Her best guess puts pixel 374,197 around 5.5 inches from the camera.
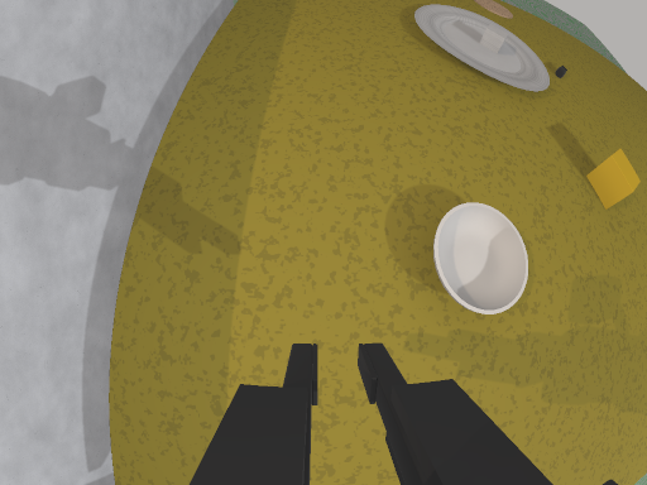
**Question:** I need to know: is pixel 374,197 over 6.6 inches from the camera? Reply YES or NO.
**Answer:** YES

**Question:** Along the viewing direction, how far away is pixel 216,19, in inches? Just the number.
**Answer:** 19.3

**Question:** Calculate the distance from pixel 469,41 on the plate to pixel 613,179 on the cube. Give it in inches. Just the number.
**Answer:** 11.5

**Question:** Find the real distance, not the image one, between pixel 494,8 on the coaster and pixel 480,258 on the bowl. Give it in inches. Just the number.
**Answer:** 25.1

